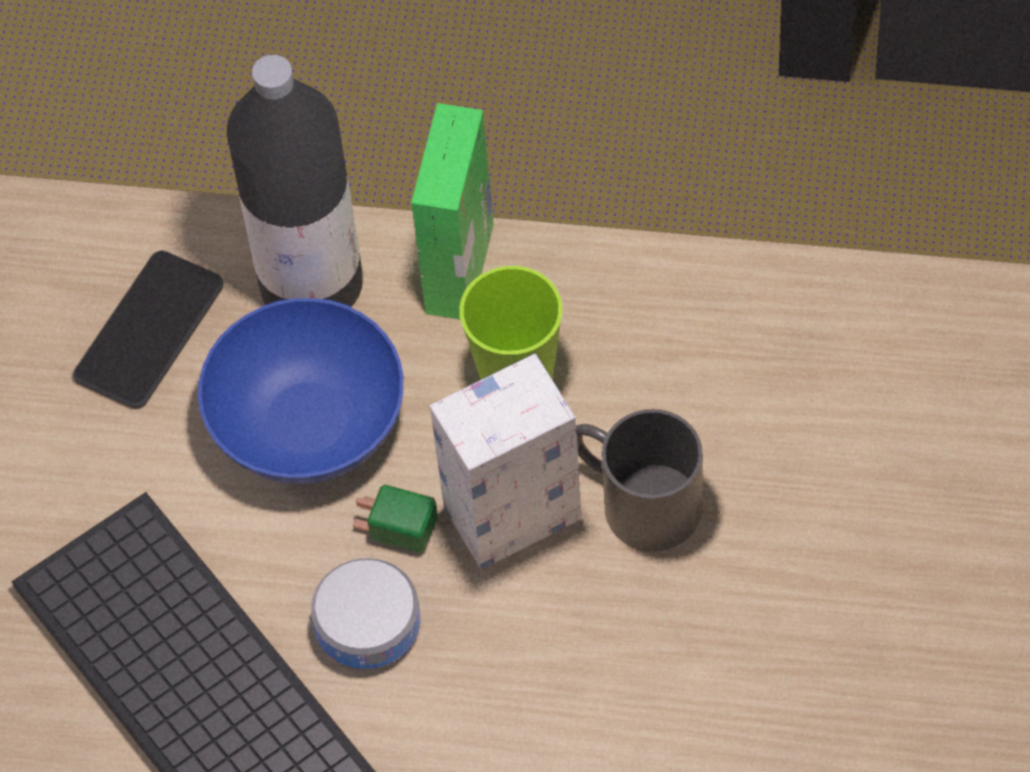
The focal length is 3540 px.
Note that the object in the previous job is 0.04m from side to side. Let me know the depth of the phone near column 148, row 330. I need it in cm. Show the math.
Real size ~ 6.8 cm
Endpoints: (116, 307), (180, 350)
Size in pixels = sqrt((180 - 116)**2 + (350 - 307)**2) = 77 px
Depth = focal length * real size / size in pixels = 3540 * 6.8 / 77 = 312.6 cm
